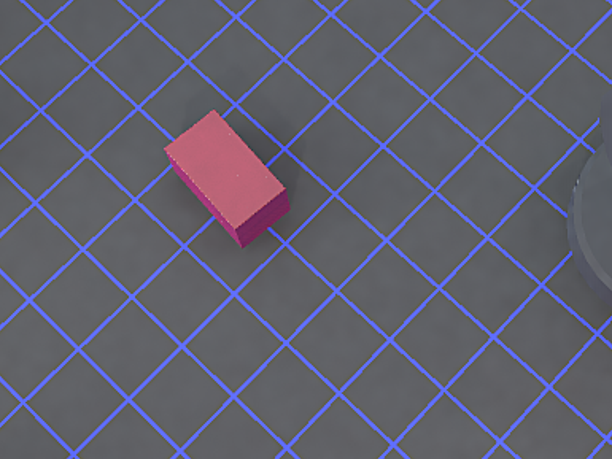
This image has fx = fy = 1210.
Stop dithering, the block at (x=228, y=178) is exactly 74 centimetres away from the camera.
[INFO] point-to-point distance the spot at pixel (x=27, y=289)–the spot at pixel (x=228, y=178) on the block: 15 centimetres
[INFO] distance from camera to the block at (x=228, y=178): 74 centimetres
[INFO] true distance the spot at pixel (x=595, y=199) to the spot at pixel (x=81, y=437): 34 centimetres
